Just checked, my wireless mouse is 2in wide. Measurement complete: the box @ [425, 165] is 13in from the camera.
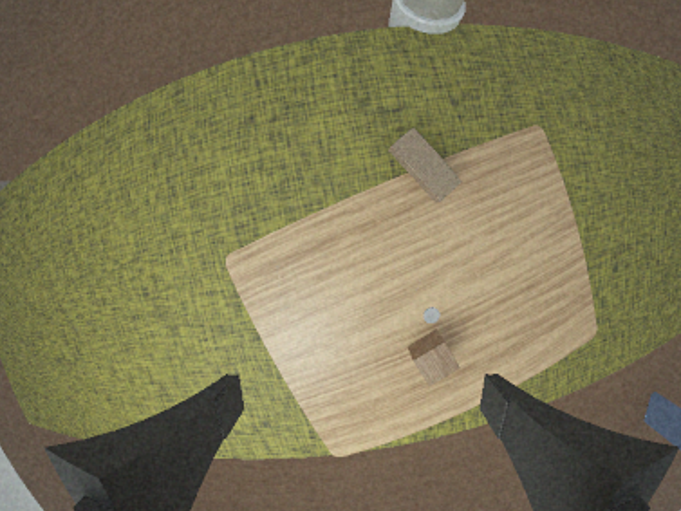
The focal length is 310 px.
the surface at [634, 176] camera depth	13.3in
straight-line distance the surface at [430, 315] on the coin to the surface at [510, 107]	11.8in
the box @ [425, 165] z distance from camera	13in
